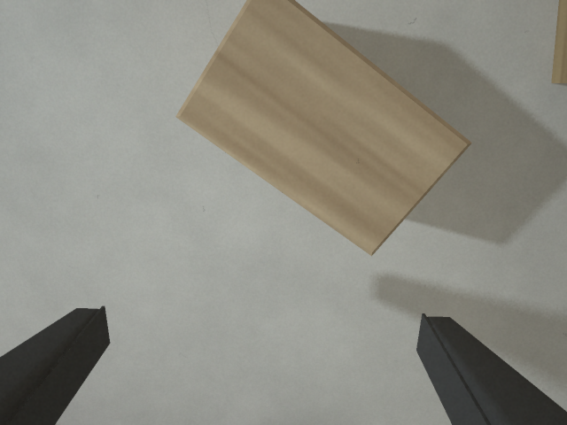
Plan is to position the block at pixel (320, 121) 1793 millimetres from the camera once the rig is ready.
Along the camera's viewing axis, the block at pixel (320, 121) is 101 millimetres out.
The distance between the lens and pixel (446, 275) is 170 millimetres.
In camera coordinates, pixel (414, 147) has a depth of 102 millimetres.
